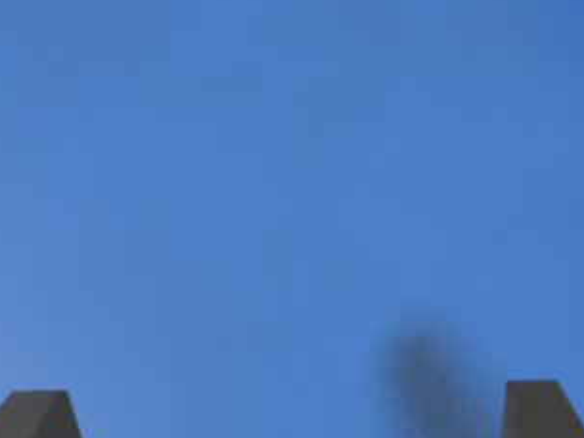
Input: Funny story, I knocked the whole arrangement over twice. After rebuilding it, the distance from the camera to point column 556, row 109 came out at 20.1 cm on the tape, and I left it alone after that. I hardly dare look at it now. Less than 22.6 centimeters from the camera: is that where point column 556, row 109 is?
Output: yes
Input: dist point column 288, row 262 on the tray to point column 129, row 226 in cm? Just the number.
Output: 3.6
